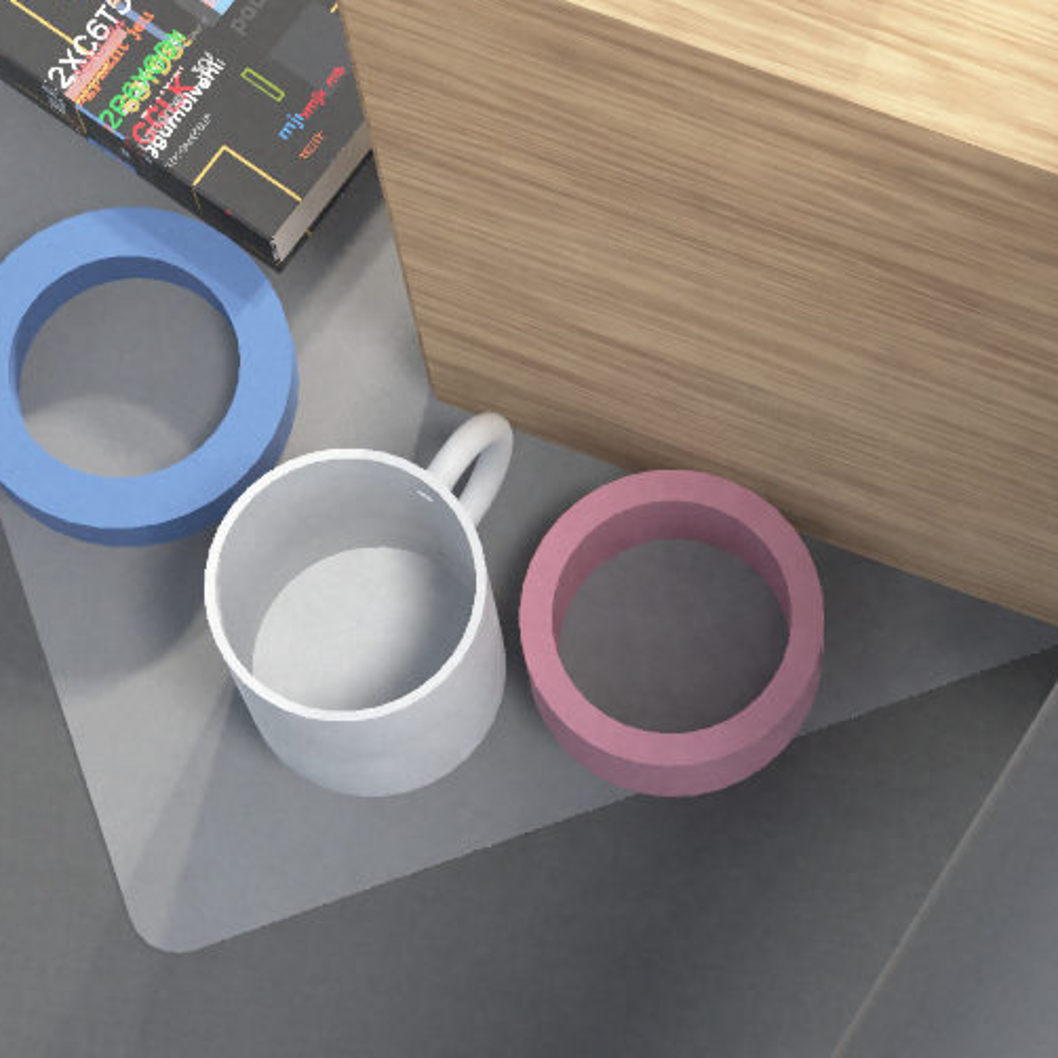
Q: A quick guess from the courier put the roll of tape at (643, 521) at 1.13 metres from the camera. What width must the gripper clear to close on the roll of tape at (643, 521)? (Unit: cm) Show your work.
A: Distance ≈ 144.5 cm
Opposite edges: (521, 633), (823, 633)
Span in the image = 823 - 521 = 302 px
Focal length ≈ 4580 px
True span = distance · span in the image / focal length = 144.5 · 302 / 4580 = 9.5 cm
